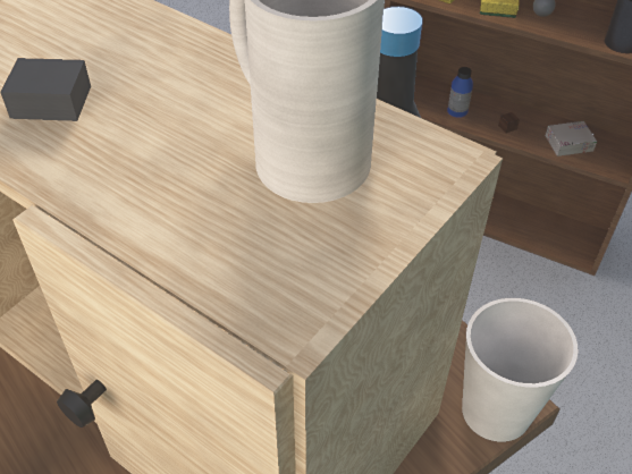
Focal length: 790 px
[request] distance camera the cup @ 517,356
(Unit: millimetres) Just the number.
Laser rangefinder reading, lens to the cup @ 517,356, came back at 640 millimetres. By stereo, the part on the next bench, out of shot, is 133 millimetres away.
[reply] 640
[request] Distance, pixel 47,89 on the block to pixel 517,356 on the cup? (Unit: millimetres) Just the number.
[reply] 413
